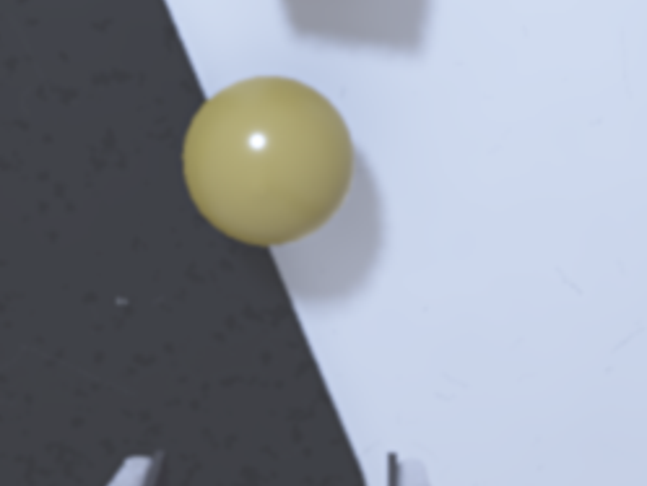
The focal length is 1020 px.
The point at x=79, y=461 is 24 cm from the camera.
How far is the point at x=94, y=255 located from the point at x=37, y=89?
Straight line: 3.7 cm.
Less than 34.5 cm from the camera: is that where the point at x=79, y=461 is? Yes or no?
yes
